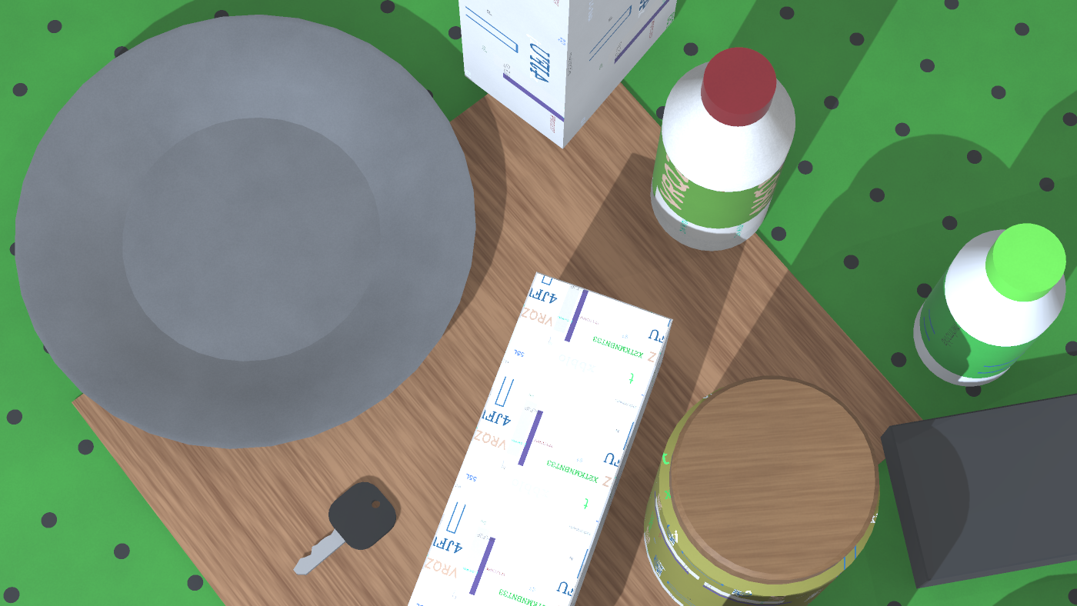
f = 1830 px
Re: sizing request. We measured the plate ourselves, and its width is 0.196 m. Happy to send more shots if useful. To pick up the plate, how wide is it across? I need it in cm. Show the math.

True span: about 19.6 cm (from the question)
Answer: 19.6 cm
